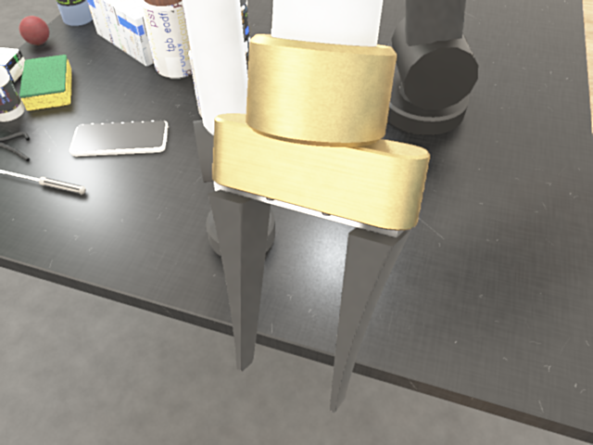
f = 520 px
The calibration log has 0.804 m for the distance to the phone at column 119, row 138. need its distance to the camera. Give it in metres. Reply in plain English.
It's 0.804 m away.
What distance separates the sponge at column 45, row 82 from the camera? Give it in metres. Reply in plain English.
That's 0.86 m.
